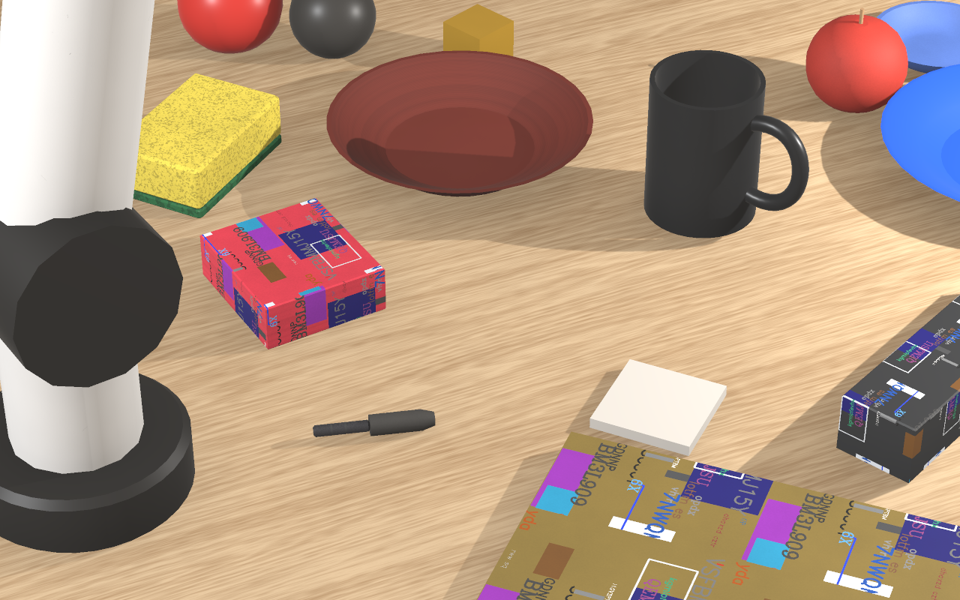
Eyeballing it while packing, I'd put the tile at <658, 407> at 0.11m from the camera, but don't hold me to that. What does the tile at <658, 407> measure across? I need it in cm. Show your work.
Distance from the camera ≈ 132.7 cm
Opposite edges: (607, 392), (708, 421)
Apparent span = sqrt((708 - 607)^2 + (421 - 392)^2) = 105 px
Focal length ≈ 2480 px
Actual span = distance from the camera * apparent span / focal length = 132.7 * 105 / 2480 = 5.6 cm
